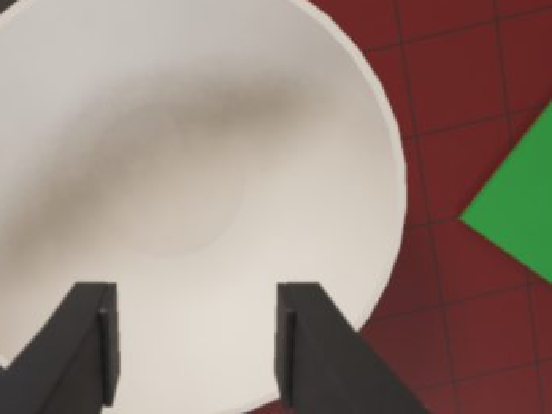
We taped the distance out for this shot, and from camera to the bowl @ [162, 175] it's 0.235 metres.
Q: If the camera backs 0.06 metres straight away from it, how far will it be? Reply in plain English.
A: Going by the figure you gave, it's 0.295 metres.
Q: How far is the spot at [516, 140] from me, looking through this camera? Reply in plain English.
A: 0.264 metres.
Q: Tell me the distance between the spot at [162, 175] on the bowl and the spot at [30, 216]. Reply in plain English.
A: 0.057 metres
